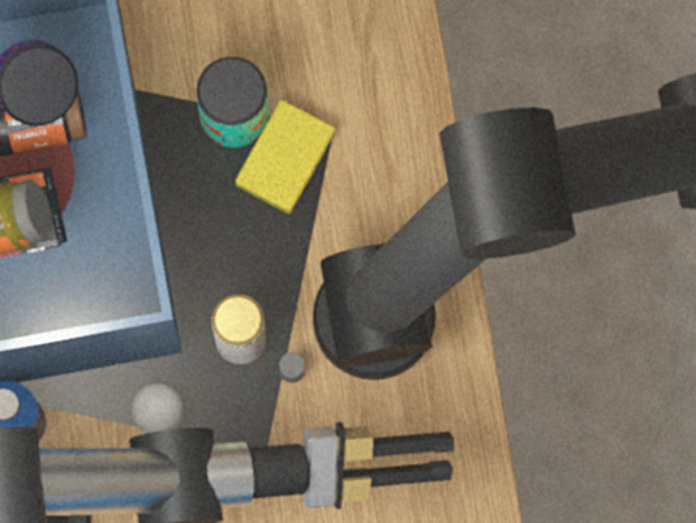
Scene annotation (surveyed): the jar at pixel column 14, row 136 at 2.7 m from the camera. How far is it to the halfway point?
That comes to 1.35 m.
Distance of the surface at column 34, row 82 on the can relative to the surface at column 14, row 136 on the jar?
Straight line: 0.07 m.
